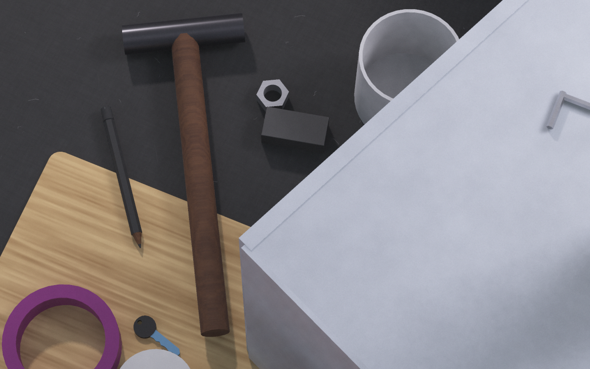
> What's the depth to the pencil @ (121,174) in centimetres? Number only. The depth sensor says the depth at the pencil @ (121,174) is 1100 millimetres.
110
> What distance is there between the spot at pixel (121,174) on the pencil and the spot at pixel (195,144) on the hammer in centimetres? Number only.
5.3
